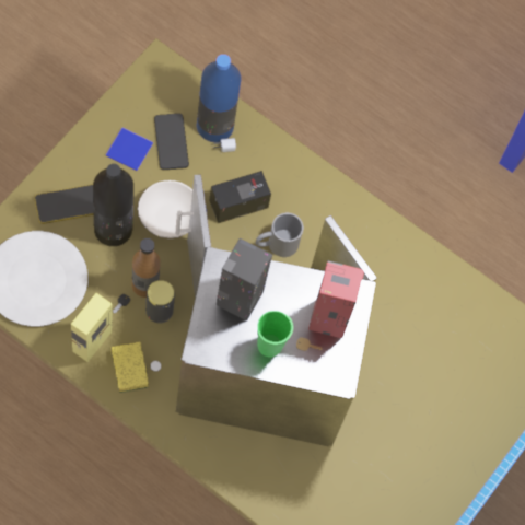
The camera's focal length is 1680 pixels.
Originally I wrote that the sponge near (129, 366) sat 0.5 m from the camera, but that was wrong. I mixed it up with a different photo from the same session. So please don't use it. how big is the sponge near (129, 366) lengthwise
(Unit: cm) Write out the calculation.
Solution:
Distance from the camera ≈ 365.8 cm
Edges: (125, 345), (134, 389)
Apparent size = √((134 − 125)² + (389 − 345)²) = 45 px
Actual size = distance from the camera × apparent size ÷ focal length = 365.8 × 45 ÷ 1680 = 9.8 cm
